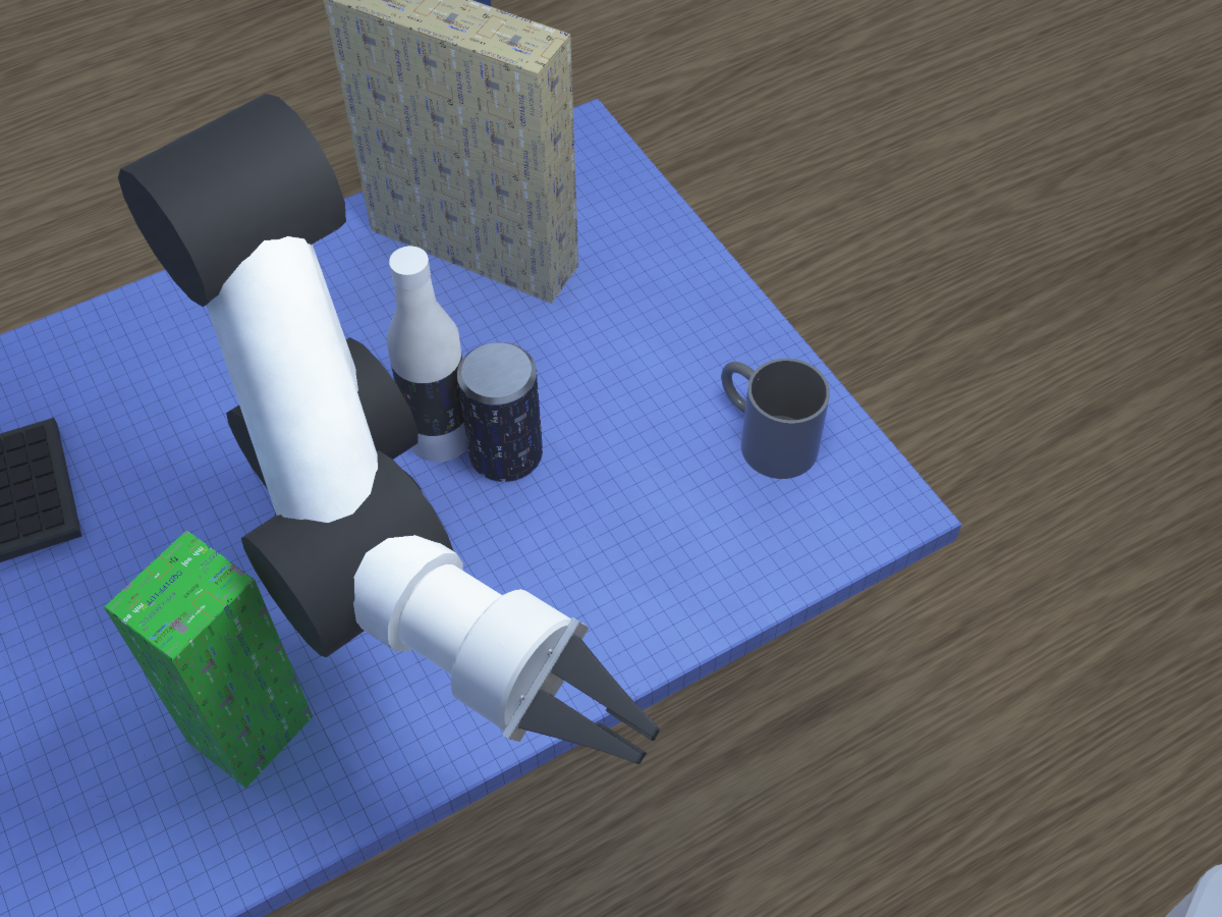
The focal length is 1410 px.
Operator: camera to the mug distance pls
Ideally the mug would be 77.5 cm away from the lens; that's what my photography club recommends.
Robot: Approximately 126.6 cm
